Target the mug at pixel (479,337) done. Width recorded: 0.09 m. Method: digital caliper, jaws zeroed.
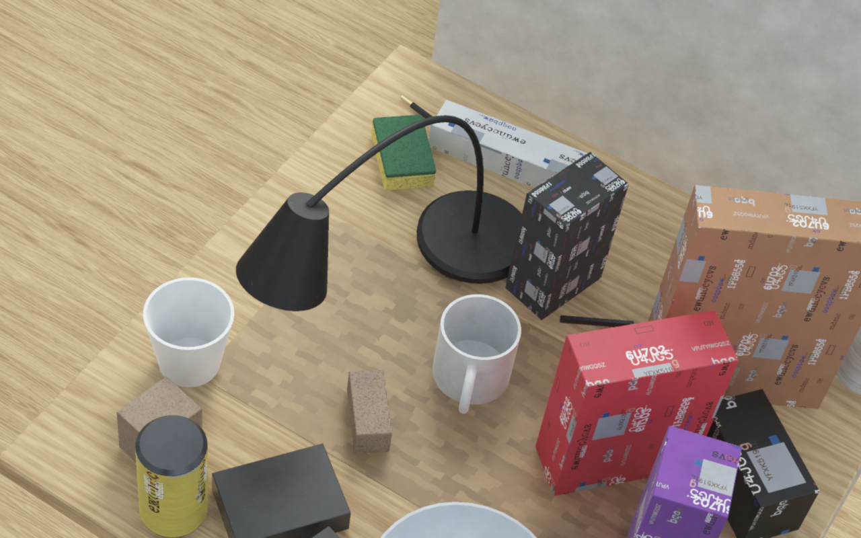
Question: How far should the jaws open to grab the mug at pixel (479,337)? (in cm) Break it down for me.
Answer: Real span = 9.0 cm (given)
There's nothing to calculate: the width is 9.0 cm.
